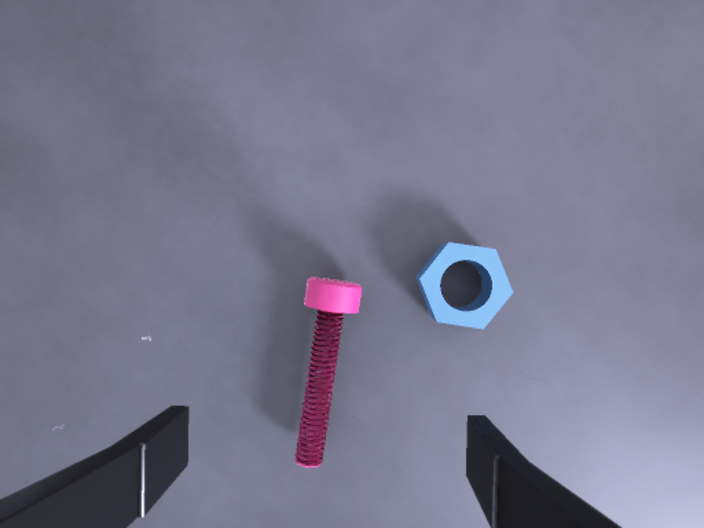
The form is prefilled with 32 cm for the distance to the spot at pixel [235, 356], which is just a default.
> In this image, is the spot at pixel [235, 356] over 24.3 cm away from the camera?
No.
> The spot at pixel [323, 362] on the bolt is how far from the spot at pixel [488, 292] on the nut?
7.2 cm.
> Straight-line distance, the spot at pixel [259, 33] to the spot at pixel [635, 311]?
20.3 cm.
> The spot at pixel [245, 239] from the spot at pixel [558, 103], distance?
14.8 cm.
